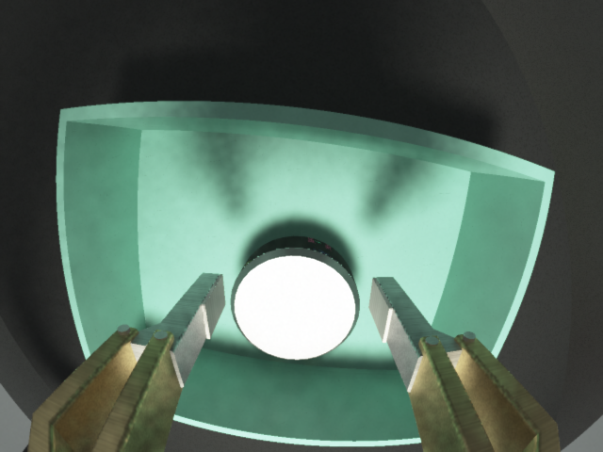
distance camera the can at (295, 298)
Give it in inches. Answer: 6.7
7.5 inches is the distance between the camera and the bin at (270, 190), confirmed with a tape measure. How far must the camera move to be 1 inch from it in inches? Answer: 6.5
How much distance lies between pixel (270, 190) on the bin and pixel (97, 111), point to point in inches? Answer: 4.8
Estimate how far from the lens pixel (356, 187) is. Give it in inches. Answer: 7.4
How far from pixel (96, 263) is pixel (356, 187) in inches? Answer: 7.2
